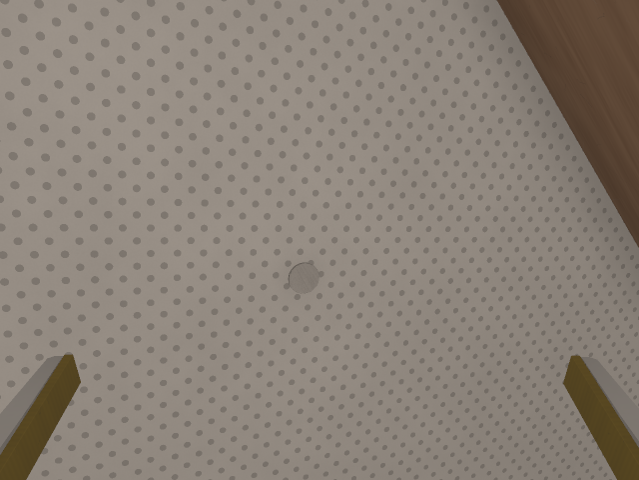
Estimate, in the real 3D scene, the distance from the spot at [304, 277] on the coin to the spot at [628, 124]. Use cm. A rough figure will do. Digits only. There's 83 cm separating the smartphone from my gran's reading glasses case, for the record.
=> 20
